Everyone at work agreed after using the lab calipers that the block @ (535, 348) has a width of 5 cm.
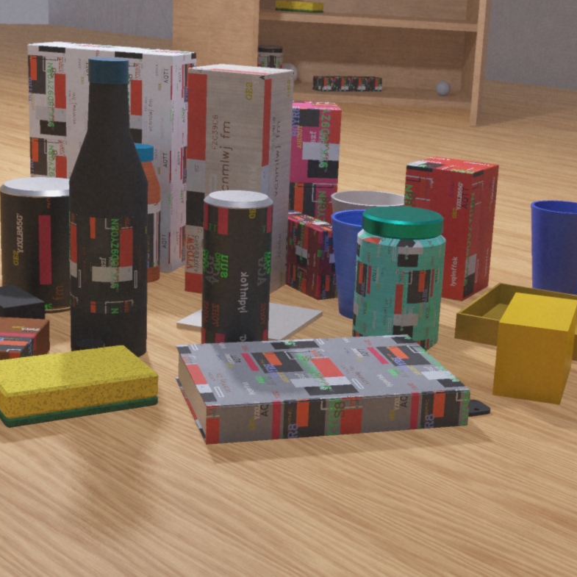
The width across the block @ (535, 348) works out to 5 cm.
